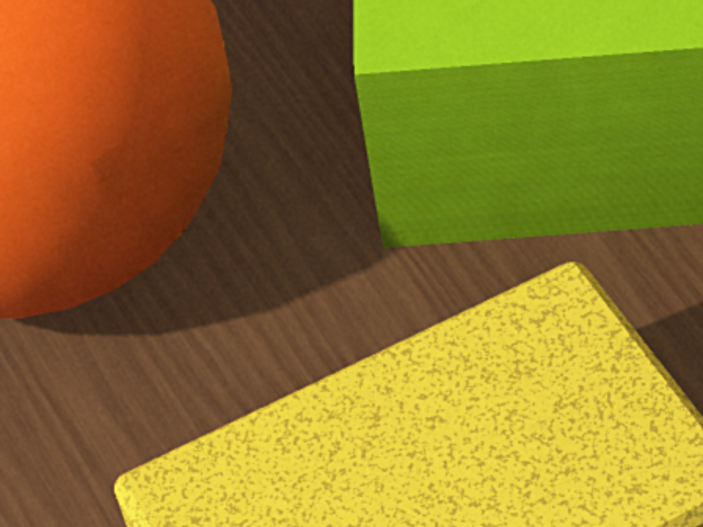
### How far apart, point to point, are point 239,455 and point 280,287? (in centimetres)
6.3

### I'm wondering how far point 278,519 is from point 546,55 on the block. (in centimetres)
9.3

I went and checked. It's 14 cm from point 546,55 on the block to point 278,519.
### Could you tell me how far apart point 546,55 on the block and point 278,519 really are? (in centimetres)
14

